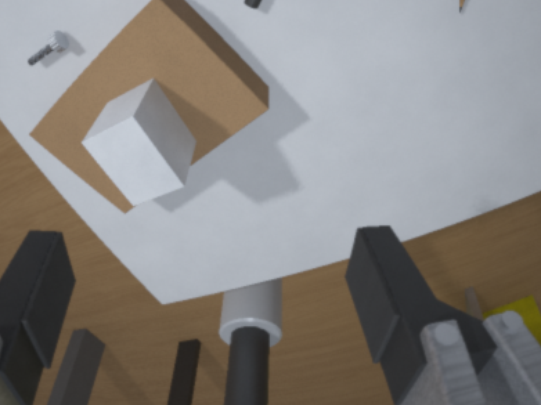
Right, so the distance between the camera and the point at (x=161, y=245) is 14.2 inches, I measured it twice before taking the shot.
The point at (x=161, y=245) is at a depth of 14.2 inches.
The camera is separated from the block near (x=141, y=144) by 7.9 inches.
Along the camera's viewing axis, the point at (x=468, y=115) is 10.8 inches out.
